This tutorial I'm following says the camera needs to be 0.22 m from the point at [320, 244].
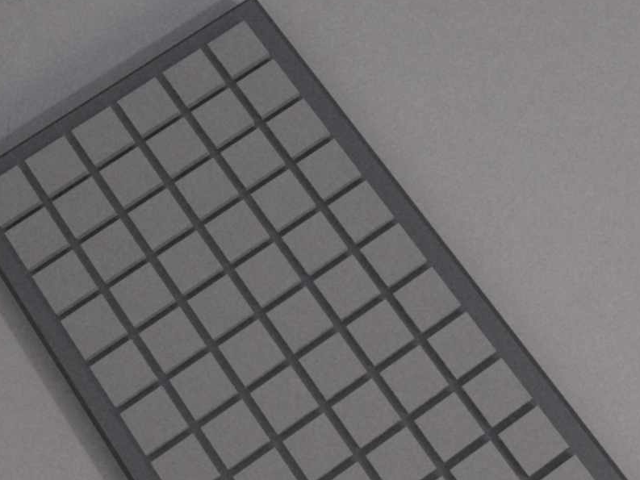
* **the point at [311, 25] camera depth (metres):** 0.4
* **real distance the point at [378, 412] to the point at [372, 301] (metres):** 0.04
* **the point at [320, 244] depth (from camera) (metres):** 0.36
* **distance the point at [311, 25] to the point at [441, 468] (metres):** 0.17
